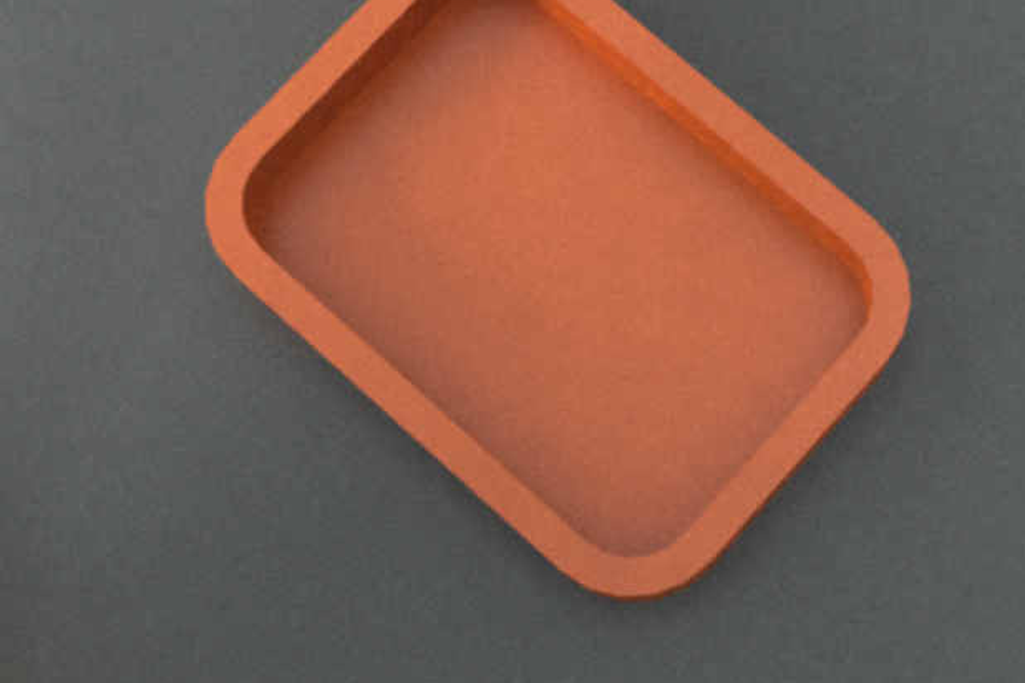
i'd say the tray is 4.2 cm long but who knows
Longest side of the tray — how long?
12.3 cm
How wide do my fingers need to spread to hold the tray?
8.8 cm
